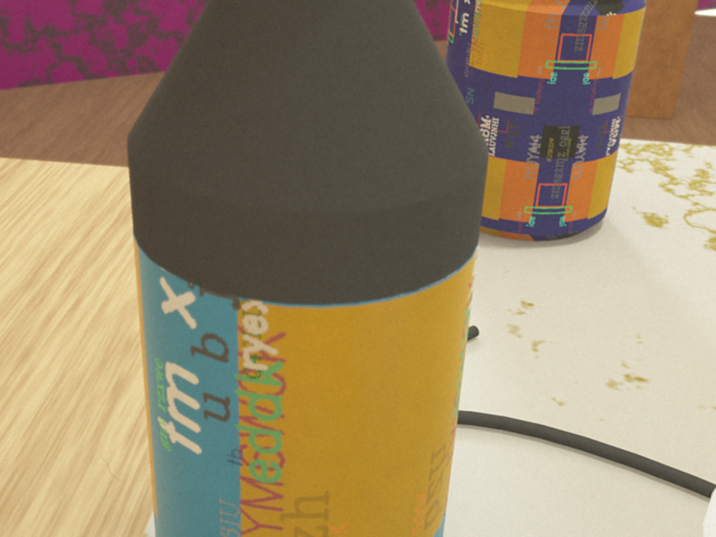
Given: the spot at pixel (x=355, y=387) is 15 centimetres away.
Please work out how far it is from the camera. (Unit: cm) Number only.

15

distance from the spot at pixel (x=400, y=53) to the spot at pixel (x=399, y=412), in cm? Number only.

5.9

